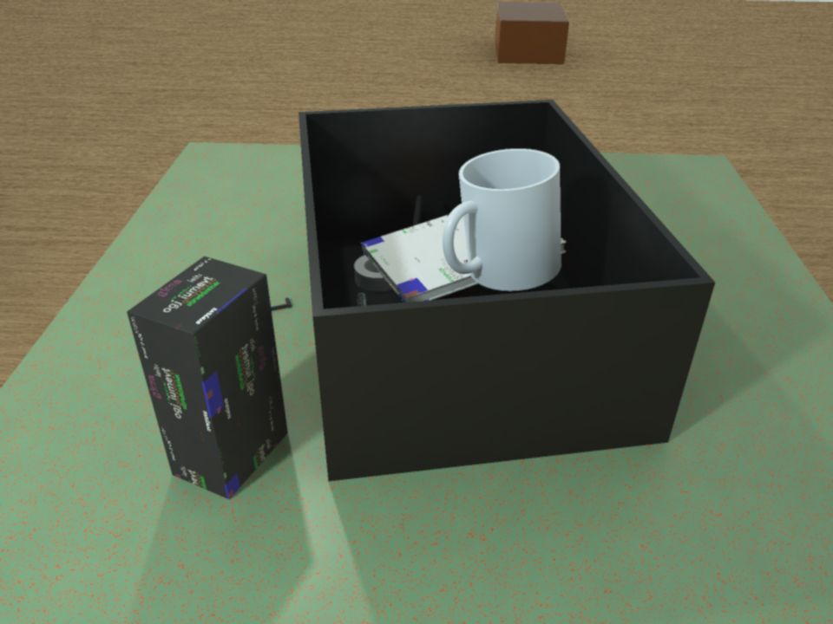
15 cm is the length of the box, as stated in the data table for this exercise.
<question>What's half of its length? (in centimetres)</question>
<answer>7.5 cm</answer>
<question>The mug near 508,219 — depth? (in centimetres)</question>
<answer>roughly 50.2 cm</answer>
